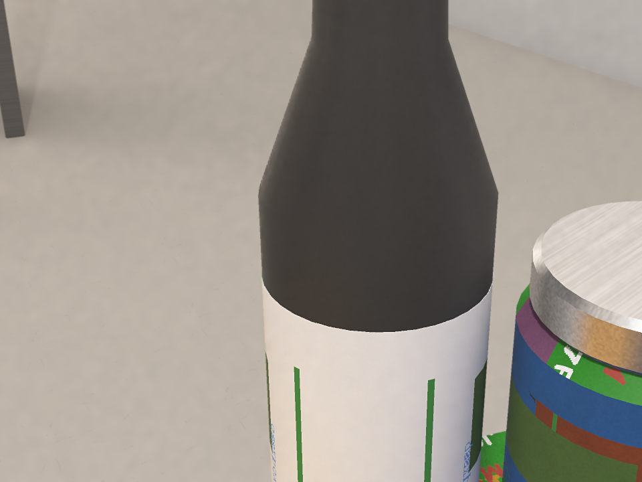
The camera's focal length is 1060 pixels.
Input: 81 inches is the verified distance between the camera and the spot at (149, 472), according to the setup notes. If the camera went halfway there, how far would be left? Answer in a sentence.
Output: Going by the figure you gave, it's 40.5 inches.
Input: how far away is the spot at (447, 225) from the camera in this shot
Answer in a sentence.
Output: The depth is 11.7 inches.
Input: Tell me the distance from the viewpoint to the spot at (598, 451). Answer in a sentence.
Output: It's 12.5 inches away.
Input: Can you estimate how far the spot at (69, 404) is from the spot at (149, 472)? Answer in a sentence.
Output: I get 11.7 inches.
